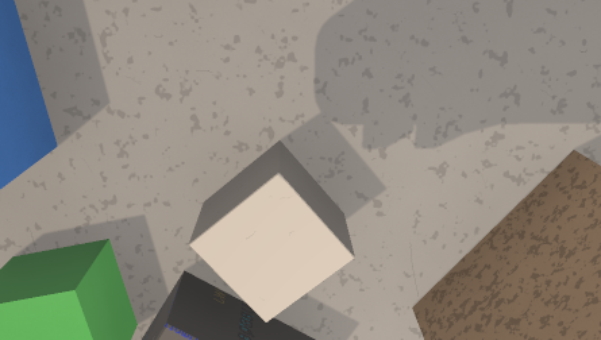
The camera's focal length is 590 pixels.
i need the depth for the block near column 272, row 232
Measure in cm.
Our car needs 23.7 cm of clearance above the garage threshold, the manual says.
20.7 cm.

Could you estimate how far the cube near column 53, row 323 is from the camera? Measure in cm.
21.4 cm.

